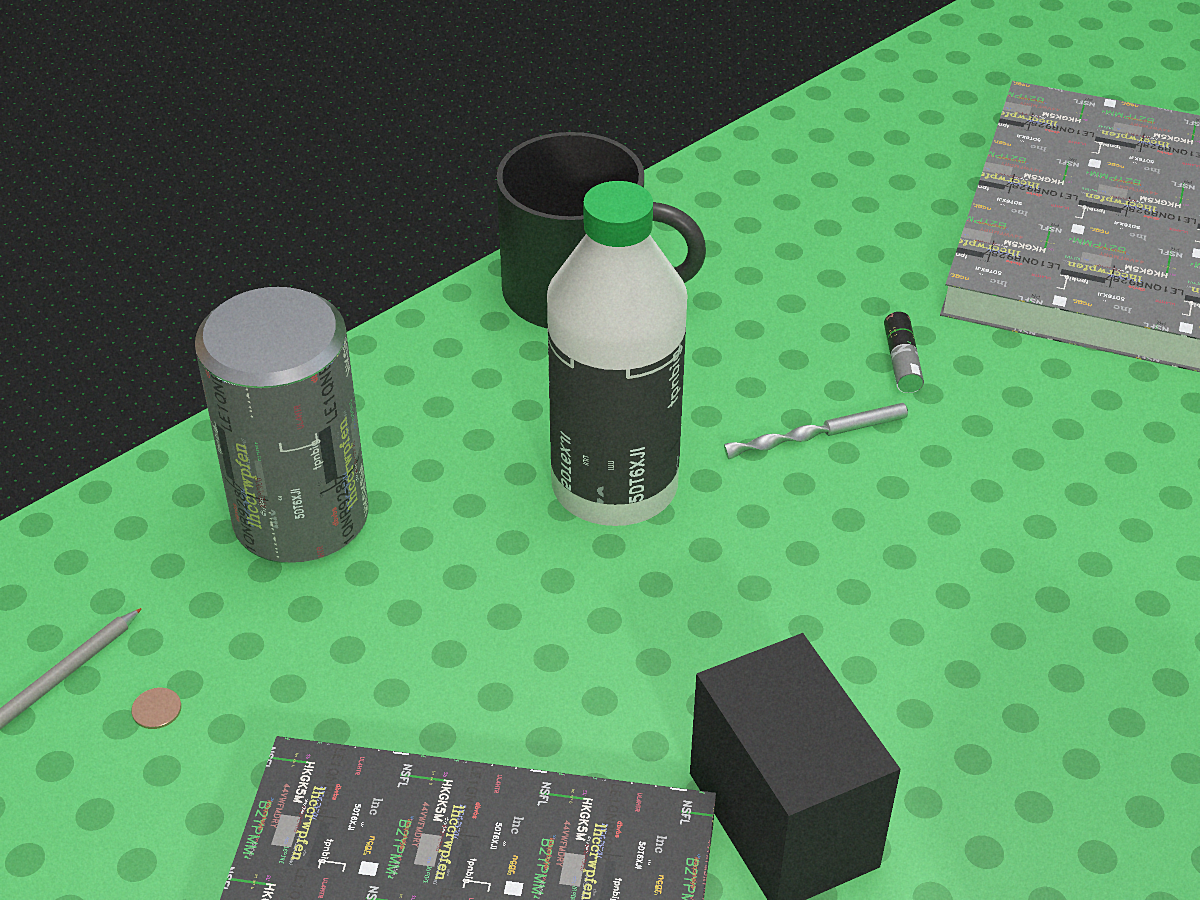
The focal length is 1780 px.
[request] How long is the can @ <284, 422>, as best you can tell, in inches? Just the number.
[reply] 5.2
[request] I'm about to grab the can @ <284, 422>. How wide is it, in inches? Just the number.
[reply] 2.5
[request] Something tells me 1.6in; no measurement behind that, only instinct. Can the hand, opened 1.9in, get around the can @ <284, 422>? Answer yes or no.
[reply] no
